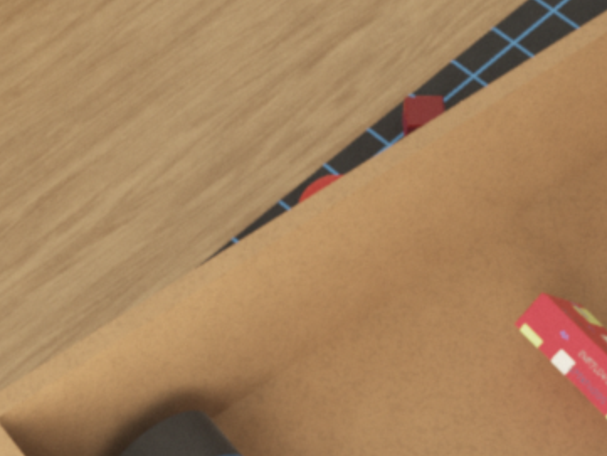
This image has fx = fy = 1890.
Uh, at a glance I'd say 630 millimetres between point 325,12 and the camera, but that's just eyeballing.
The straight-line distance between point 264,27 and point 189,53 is 116 millimetres.
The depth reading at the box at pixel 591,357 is 1253 millimetres.
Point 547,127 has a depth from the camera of 1332 millimetres.
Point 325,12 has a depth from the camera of 2707 millimetres.
